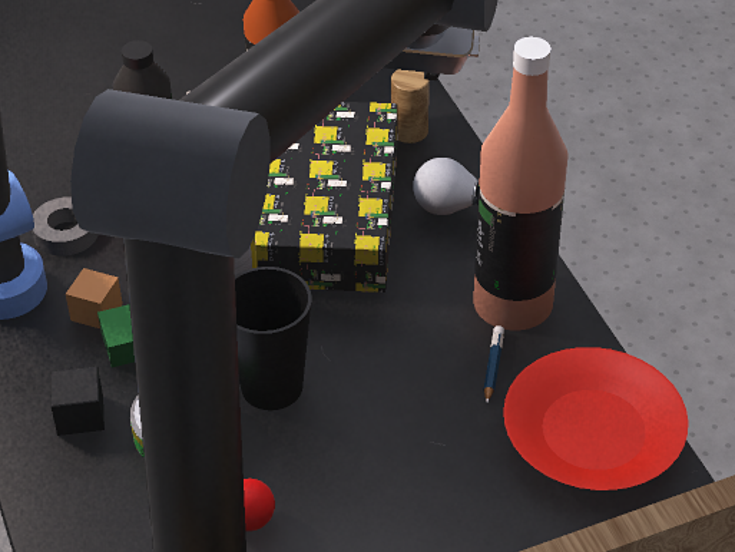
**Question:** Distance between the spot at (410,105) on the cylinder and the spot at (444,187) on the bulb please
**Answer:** 124 mm.

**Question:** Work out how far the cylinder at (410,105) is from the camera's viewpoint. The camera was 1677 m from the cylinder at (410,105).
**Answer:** It looks closer to 1677 mm, so I'd double-check that 1677 m.

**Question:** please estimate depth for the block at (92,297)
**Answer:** 1512 mm.

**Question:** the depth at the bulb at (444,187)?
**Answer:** 1596 mm.

